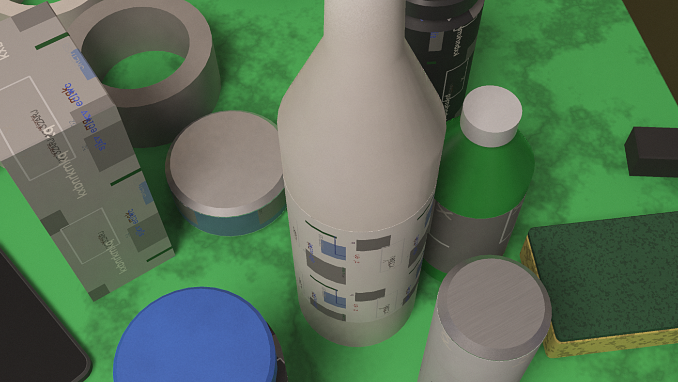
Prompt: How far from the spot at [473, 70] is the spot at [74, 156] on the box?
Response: 0.324 m

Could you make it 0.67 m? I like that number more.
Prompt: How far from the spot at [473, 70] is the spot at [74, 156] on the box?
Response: 0.324 m

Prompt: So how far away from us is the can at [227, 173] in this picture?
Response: 0.528 m

